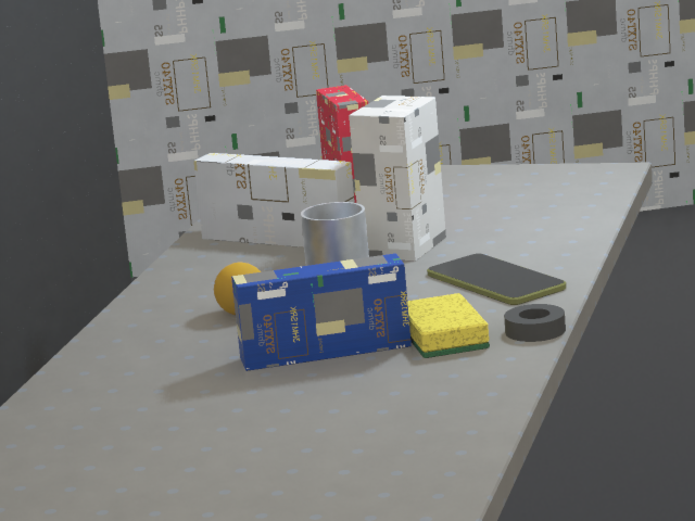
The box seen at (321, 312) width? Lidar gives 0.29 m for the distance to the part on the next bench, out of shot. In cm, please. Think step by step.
Distance from the camera ≈ 230.7 cm
Edges: (315, 265), (329, 358)
Span in the image = √((329 − 315)² + (358 − 265)²) = 94 px
Focal length ≈ 2310 px
True span = distance from the camera × span in the image / focal length = 230.7 × 94 / 2310 = 9.4 cm
